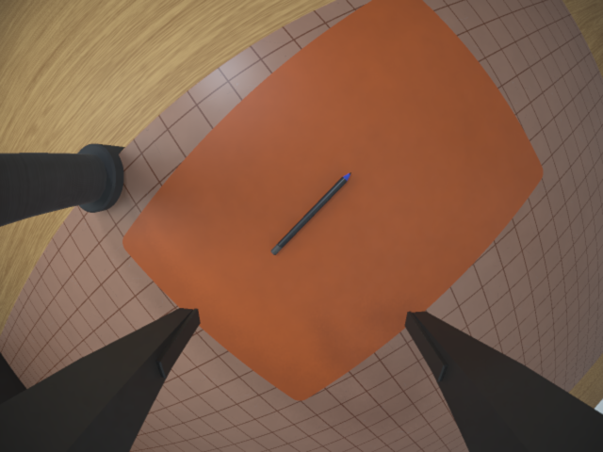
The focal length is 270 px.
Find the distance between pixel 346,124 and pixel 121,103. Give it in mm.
1012 mm
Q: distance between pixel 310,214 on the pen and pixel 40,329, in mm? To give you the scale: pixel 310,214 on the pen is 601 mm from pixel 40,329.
601 mm
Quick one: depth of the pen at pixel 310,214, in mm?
303 mm
